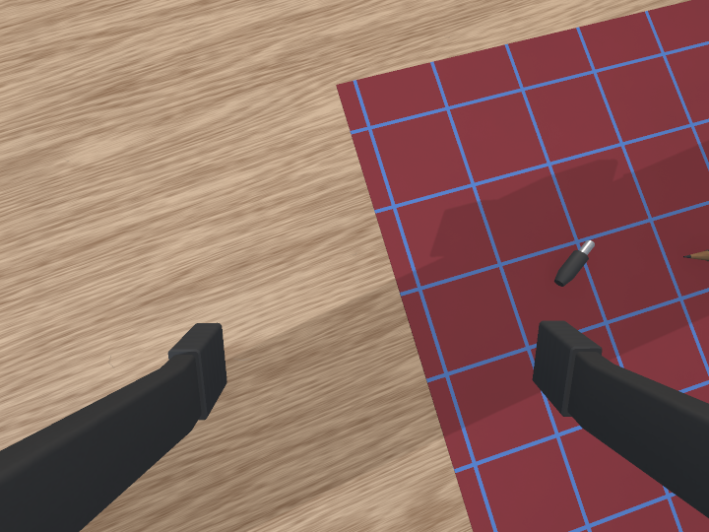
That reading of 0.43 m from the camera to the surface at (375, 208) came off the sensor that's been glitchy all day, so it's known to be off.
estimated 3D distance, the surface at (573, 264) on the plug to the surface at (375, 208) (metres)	0.124
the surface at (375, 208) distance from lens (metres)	0.24
